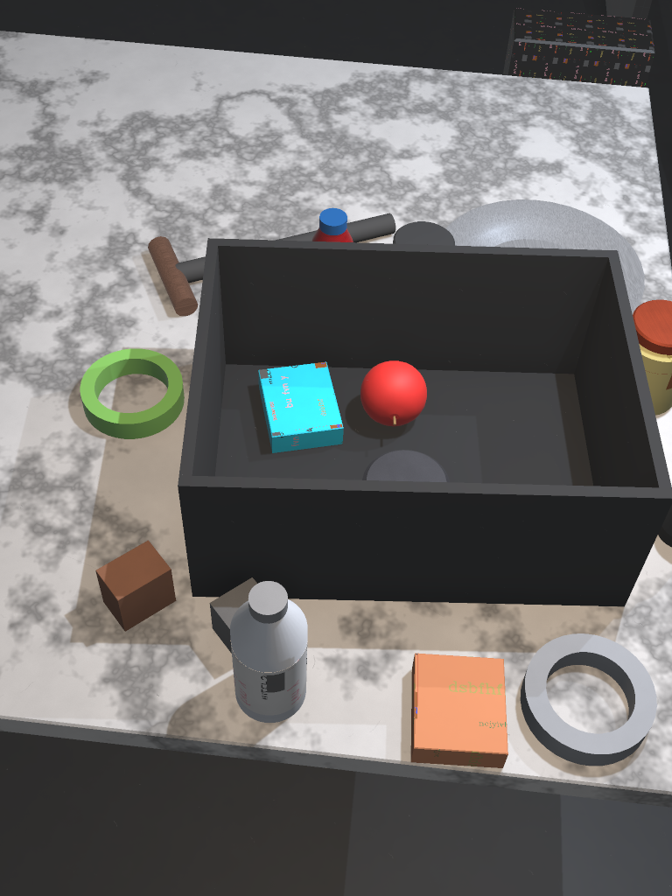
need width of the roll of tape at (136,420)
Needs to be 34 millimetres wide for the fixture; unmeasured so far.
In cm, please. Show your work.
Depth ≈ 113.5 cm
Endpoints: (82, 400), (182, 387)
Size in the image = √((182 - 82)² + (400 - 387)²) = 101 px
Focal length ≈ 1100 px
Actual size = depth × size in the image / focal length = 113.5 × 101 / 1100 = 10.4 cm
